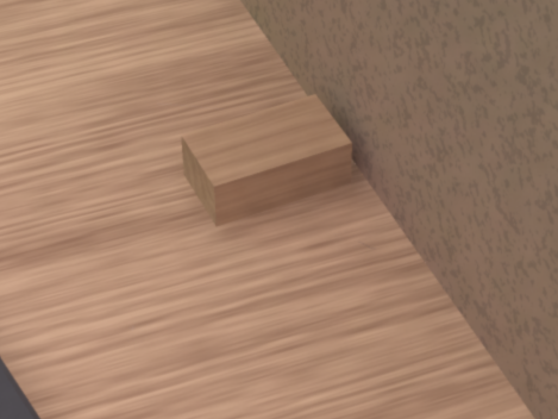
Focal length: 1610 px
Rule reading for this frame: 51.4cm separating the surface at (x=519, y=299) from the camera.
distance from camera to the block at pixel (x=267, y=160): 59.4cm.
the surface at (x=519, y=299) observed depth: 51.4cm.
